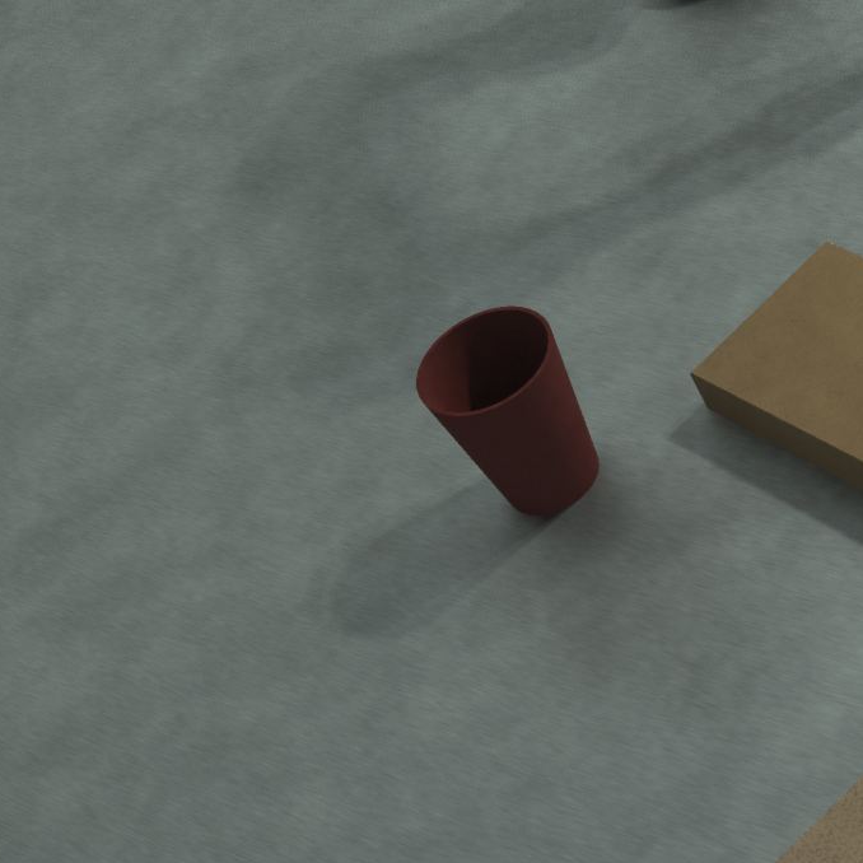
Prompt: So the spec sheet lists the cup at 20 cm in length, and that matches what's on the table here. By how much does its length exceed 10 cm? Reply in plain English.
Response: Going by the figure you gave, it's 10 cm.

